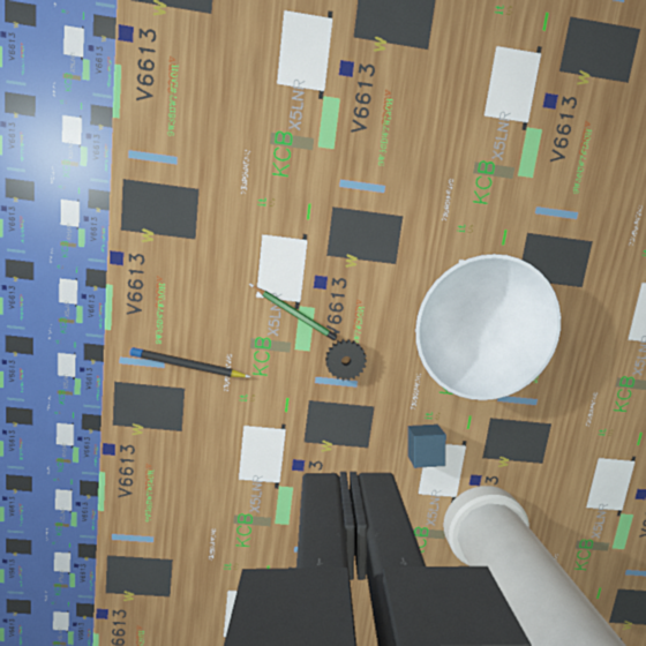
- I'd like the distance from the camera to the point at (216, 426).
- Around 440 millimetres.
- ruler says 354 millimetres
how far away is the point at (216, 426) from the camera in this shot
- 354 millimetres.
